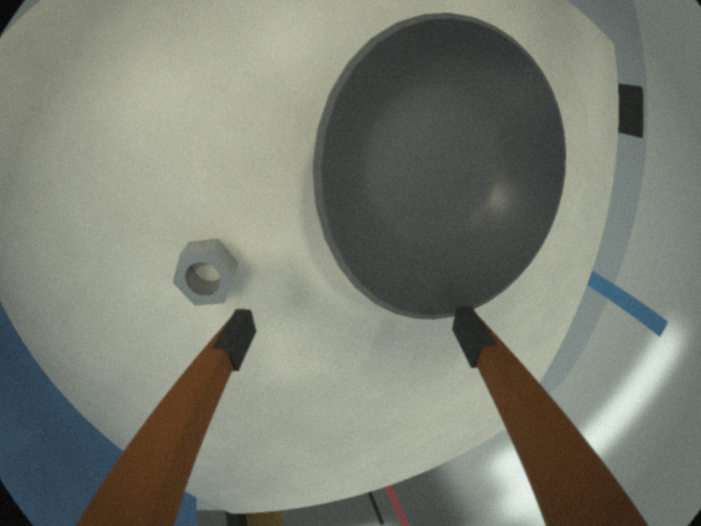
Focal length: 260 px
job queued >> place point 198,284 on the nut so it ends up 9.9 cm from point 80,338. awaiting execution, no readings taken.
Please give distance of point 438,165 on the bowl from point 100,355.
29.5 cm
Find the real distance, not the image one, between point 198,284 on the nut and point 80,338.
14.2 cm
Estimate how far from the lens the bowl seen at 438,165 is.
14.6 cm
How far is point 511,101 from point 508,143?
3 cm
